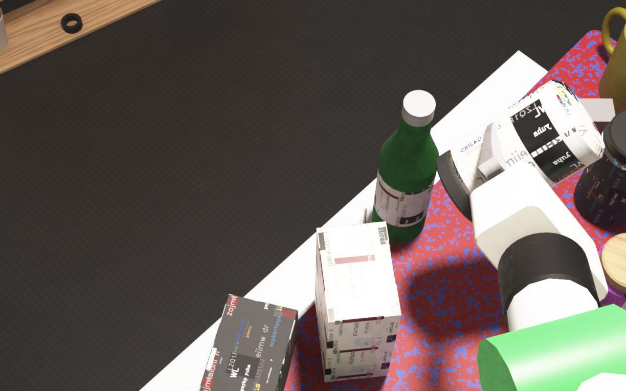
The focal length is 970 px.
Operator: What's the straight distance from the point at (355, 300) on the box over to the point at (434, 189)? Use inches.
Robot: The straight-line distance between the point at (355, 300) on the box and the point at (434, 189) is 11.3 in.
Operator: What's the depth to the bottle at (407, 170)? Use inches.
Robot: In camera coordinates, the bottle at (407, 170) has a depth of 37.9 in.
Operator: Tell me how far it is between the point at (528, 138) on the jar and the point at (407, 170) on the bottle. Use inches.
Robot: The vector from the point at (528, 138) on the jar to the point at (407, 170) on the bottle has a length of 6.3 in.
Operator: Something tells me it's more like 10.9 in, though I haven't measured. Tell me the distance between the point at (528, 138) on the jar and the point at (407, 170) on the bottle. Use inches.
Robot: The straight-line distance between the point at (528, 138) on the jar and the point at (407, 170) on the bottle is 6.3 in.
